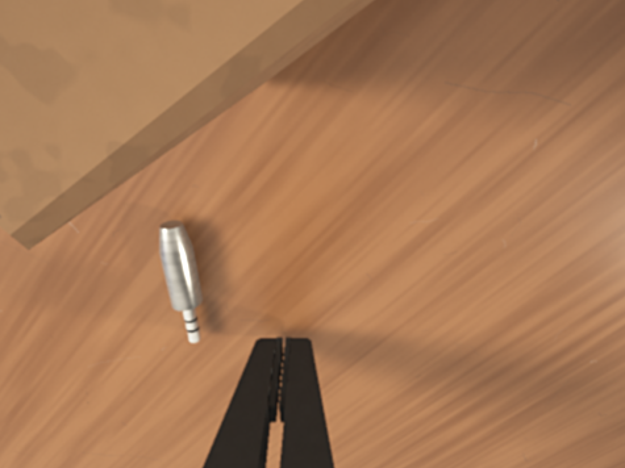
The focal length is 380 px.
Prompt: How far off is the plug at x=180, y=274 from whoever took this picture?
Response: 9.7 centimetres

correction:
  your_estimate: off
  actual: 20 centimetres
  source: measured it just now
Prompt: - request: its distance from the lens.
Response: 20 centimetres

